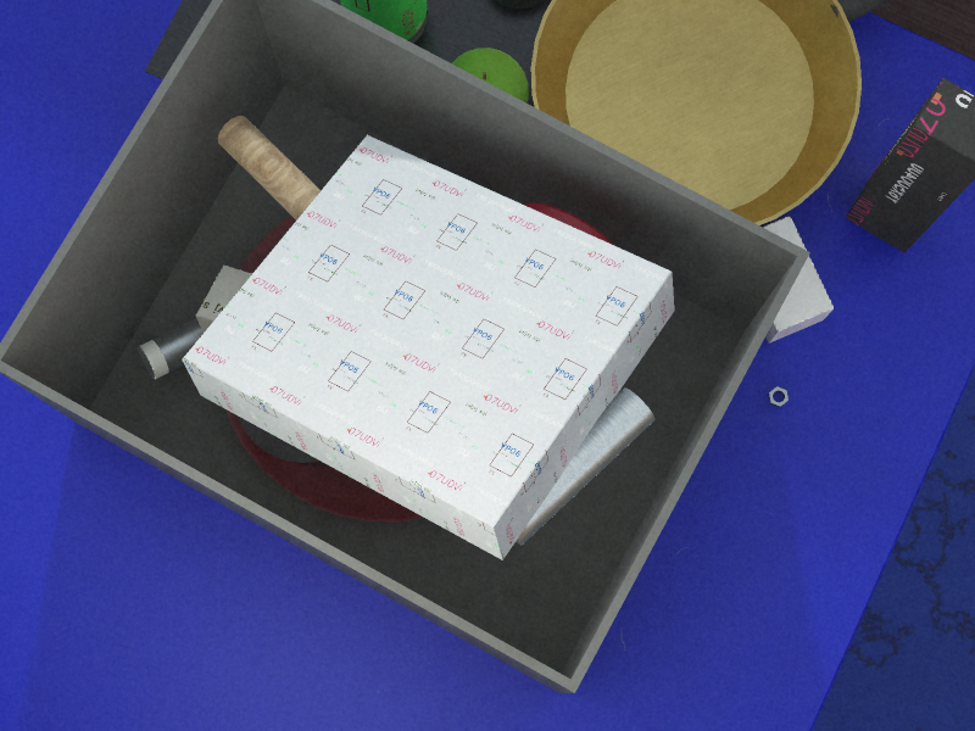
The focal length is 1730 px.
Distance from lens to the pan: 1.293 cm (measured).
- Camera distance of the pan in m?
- It looks closer to 1.293 m, so I'd double-check that 1.293 cm.
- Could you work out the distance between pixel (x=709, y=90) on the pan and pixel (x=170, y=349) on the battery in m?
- 0.443 m
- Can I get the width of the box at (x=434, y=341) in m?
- 0.23 m
